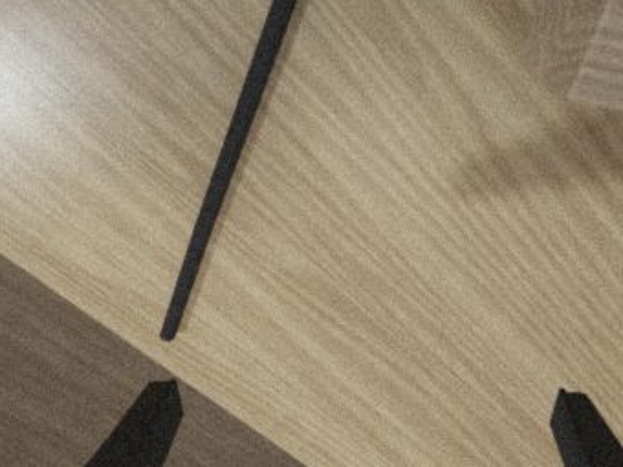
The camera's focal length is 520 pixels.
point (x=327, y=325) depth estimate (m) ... 0.2
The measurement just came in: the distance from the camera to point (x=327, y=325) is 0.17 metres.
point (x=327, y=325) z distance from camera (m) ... 0.17
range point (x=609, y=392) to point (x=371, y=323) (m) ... 0.09
